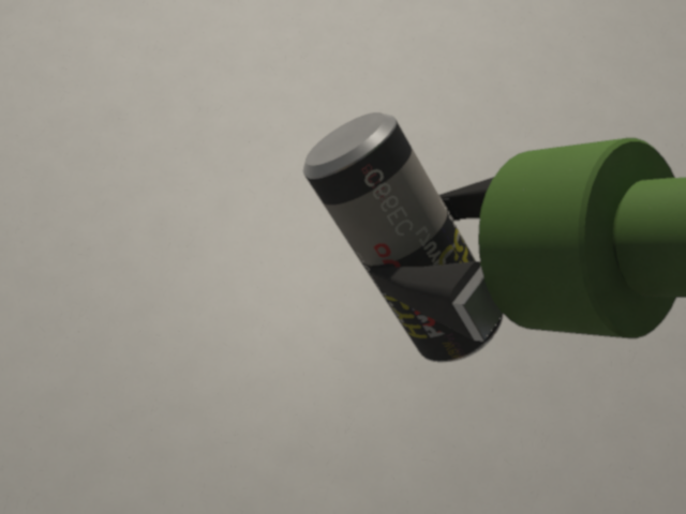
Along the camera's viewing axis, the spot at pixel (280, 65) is 176.7 cm out.
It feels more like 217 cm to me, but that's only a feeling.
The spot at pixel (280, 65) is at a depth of 176.7 cm.
